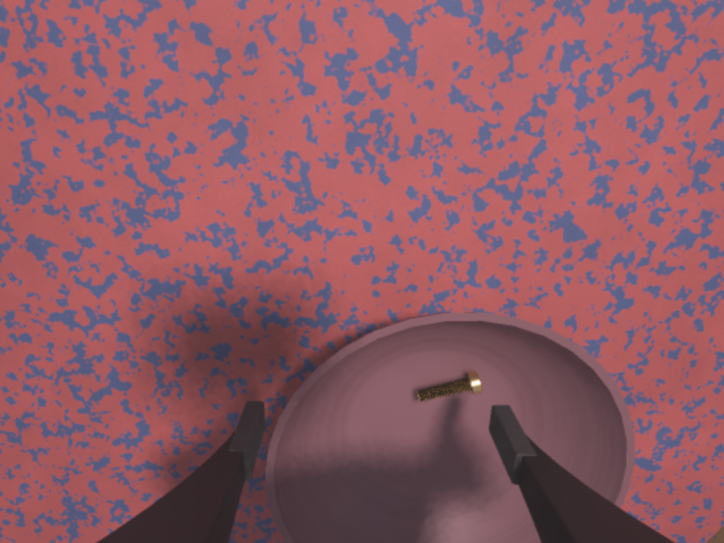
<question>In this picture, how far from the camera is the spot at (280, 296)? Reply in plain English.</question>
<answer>Maybe 17.8 cm.</answer>
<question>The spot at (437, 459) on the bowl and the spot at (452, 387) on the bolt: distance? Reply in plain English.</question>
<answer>About 4.3 cm.</answer>
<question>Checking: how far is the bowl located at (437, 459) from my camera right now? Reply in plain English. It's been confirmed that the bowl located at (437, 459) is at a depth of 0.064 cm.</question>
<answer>0.064 cm can't be right. It looks like about 20.3 cm.</answer>
